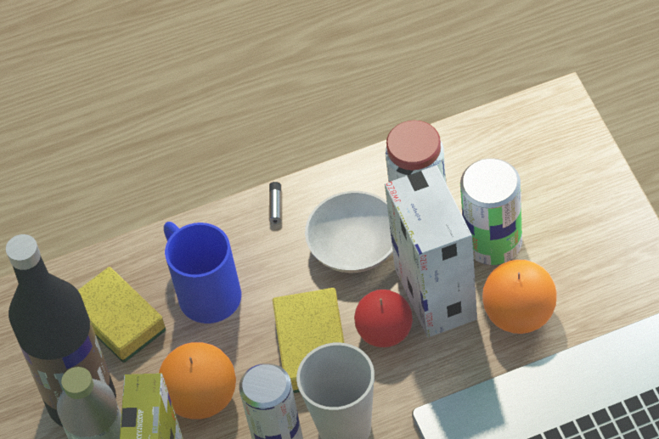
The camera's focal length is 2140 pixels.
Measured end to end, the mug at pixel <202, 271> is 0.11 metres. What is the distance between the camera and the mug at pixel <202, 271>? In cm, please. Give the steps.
True size ≈ 11.0 cm (as stated)
Edge pixels: (191, 224), (215, 322)
Size in pixels = sqrt((215 - 191)^2 + (322 - 224)^2) = 101 px
Depth = focal length * true size / size in pixels = 2140 * 11.0 / 101 = 233.1 cm
